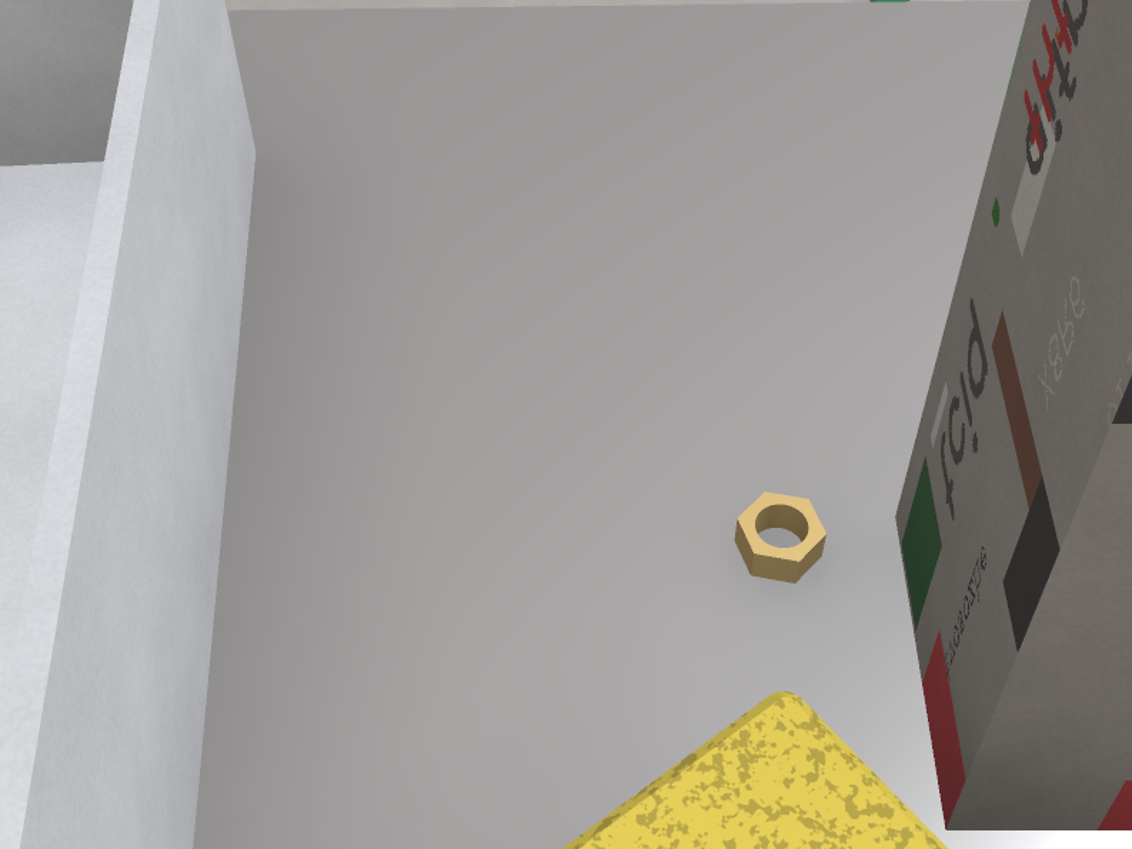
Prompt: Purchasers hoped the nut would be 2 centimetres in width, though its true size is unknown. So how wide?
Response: 1.4 centimetres

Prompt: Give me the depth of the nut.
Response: 26.6 centimetres

